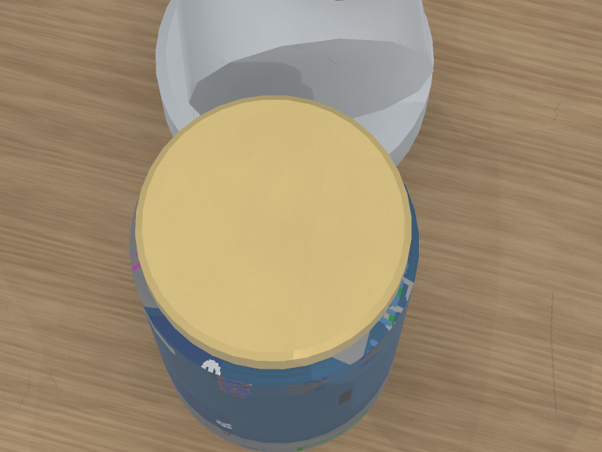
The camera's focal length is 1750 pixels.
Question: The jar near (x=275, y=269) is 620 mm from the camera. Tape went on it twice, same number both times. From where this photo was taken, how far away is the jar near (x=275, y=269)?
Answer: 620 mm

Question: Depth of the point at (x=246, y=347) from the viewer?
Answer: 612 mm

